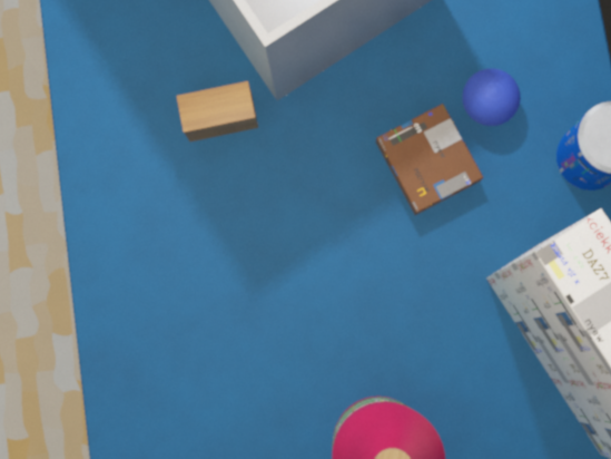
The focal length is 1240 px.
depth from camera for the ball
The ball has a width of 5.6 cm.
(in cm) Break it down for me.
Real span = 5.6 cm (as stated)
Edges: (462, 96), (520, 96)
Span in the image = 520 - 462 = 58 px
Distance from the camera = focal length * real span / span in the image = 1240 * 5.6 / 58 = 119.7 cm
